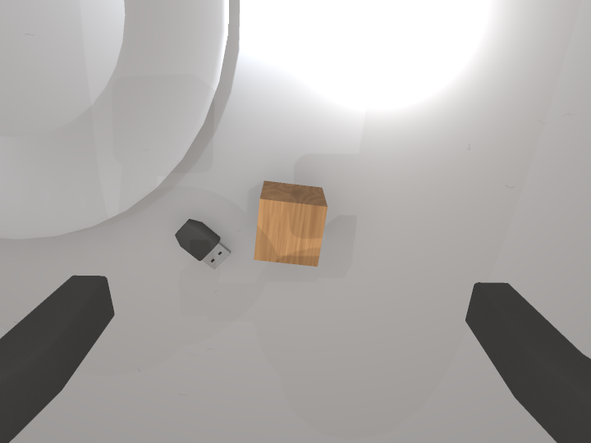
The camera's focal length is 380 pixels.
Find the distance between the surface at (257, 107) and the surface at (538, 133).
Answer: 142 mm
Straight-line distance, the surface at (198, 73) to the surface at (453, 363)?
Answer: 226 mm
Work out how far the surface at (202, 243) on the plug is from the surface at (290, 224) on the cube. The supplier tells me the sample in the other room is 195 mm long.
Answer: 55 mm
